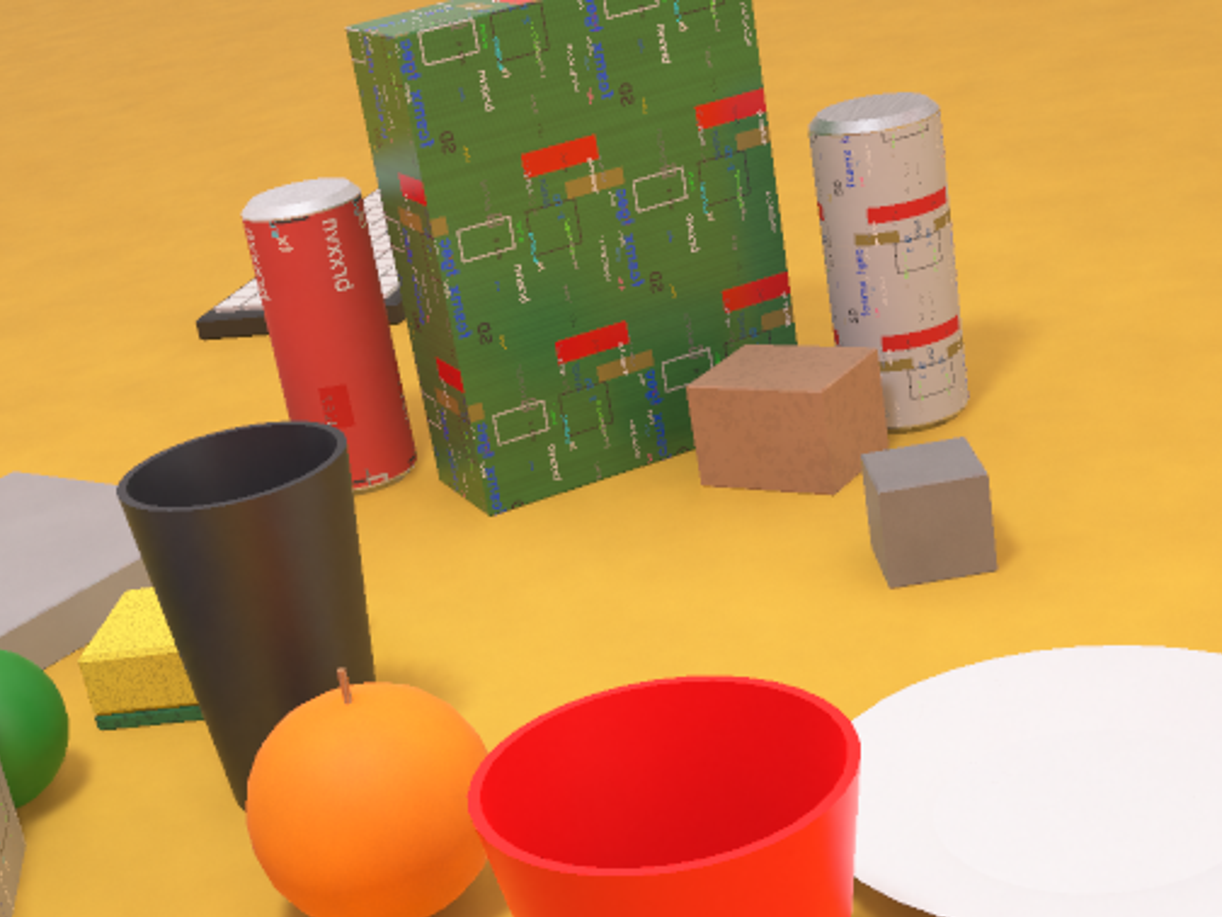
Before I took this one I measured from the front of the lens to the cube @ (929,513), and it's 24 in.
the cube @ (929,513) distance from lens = 24 in
